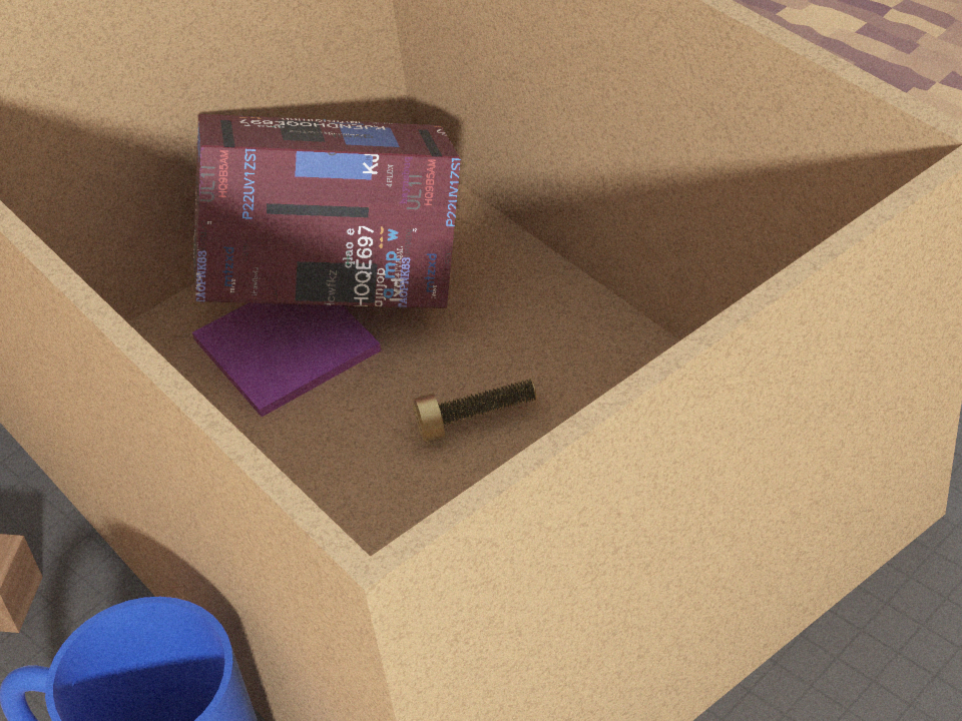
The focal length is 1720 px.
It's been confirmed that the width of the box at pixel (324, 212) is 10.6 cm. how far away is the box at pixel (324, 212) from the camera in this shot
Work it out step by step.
Real size ≈ 10.6 cm, as given
Edge pixels: (196, 207), (454, 216)
Size in the image = sqrt((454 - 196)^2 + (216 - 207)^2) = 258 px
Distance from the camera = focal length * real size / size in the image = 1720 * 10.6 / 258 = 70.7 cm
